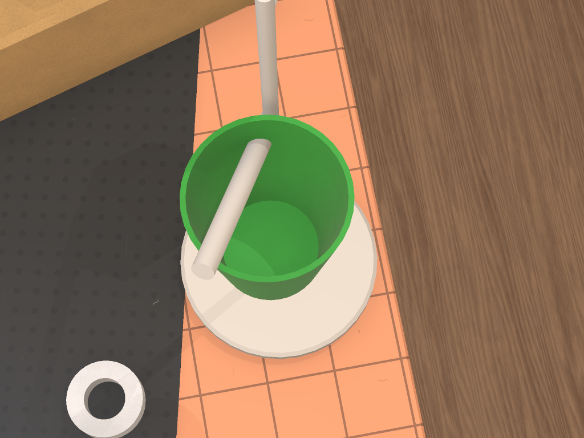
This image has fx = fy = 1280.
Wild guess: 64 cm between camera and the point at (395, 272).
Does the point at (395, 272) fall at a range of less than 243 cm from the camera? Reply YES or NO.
YES

